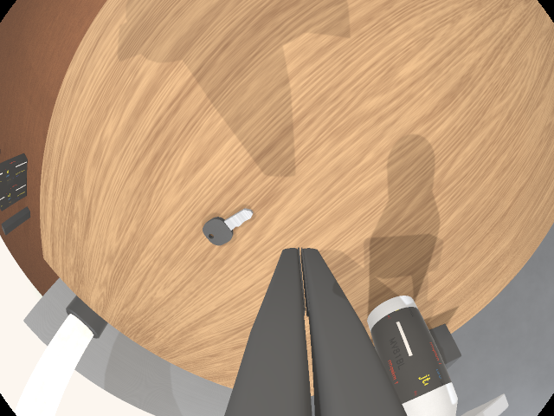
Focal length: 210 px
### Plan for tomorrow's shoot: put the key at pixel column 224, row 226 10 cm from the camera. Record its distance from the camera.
The key at pixel column 224, row 226 sits about 13.1 cm away.

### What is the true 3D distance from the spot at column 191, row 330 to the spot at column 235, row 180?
approx 19.2 cm

